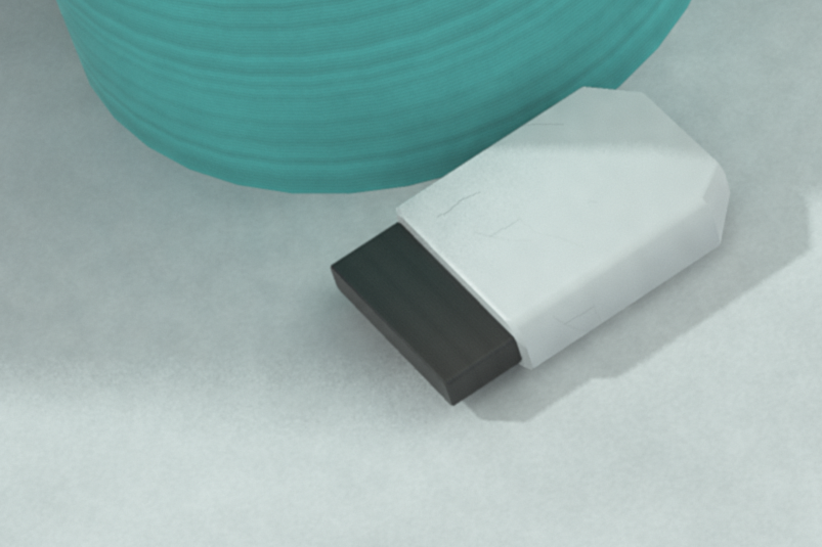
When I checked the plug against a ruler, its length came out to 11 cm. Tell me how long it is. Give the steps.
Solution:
Physical span = 11.0 cm (given)
No estimate is needed, so the answer is 11.0 cm.
